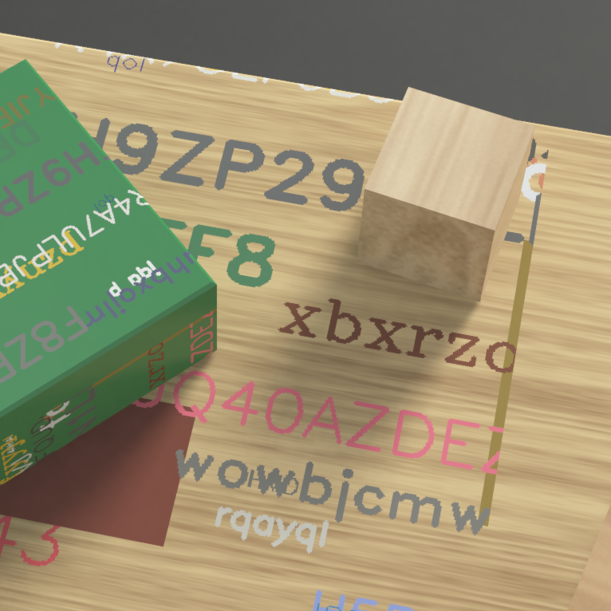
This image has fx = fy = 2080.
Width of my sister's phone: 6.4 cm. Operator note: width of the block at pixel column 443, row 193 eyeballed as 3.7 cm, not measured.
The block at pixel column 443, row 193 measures 3.2 cm across.
